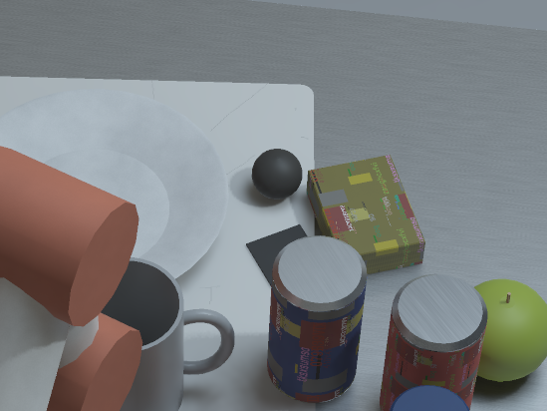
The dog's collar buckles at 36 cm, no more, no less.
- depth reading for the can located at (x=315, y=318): 147 cm
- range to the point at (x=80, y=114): 170 cm
